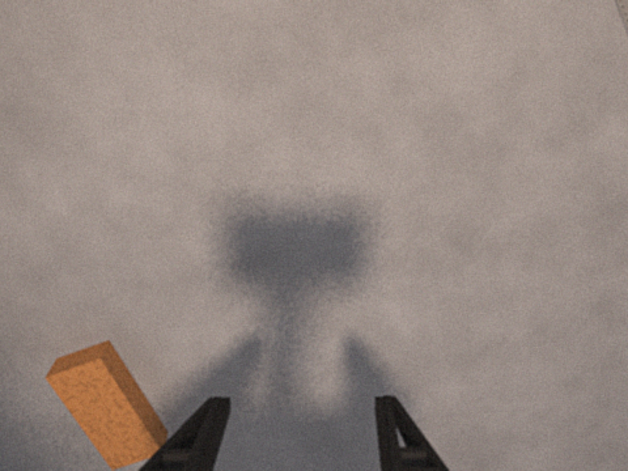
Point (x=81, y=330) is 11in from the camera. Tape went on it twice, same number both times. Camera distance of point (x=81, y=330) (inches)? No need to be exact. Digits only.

11

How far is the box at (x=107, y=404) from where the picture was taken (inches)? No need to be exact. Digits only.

11

